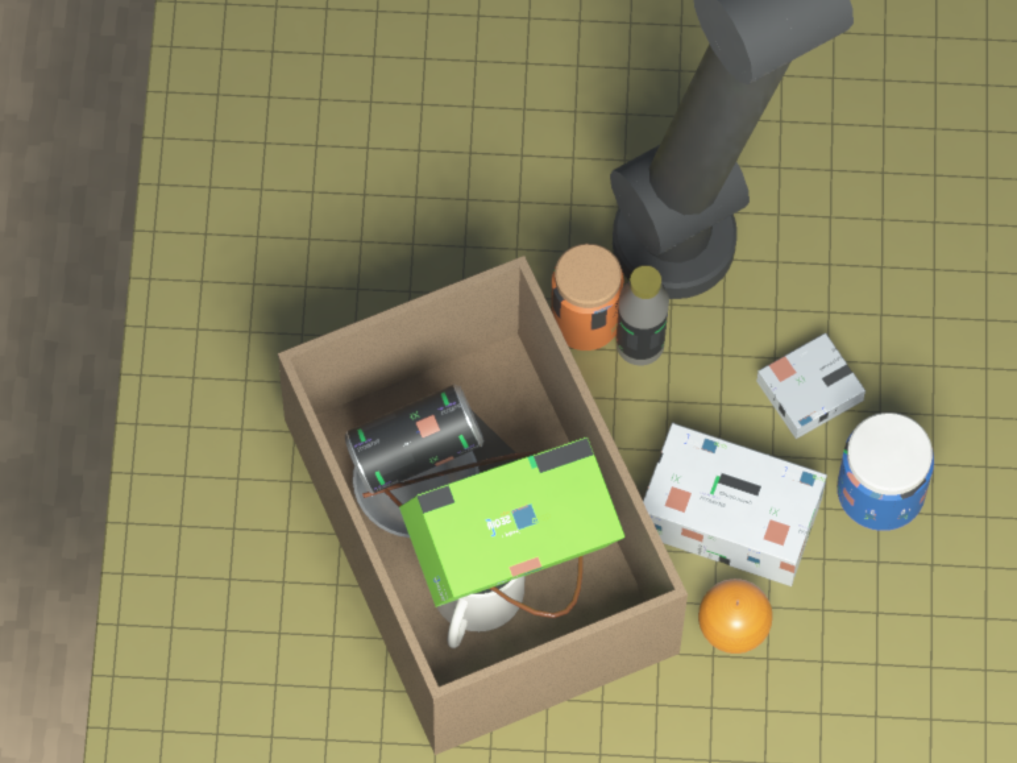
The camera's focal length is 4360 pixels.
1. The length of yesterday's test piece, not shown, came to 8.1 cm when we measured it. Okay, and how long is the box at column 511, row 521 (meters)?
0.19m
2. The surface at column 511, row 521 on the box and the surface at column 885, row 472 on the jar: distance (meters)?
0.38m
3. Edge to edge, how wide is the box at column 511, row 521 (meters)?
0.1m
